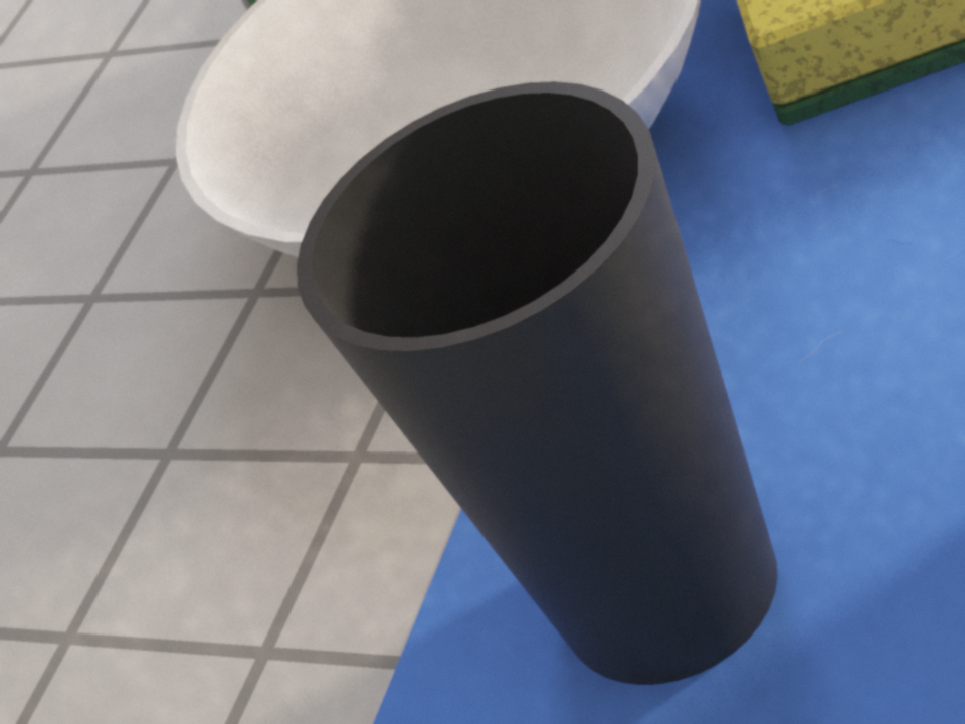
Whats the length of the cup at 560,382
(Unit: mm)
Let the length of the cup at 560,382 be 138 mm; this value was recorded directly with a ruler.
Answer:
138 mm.
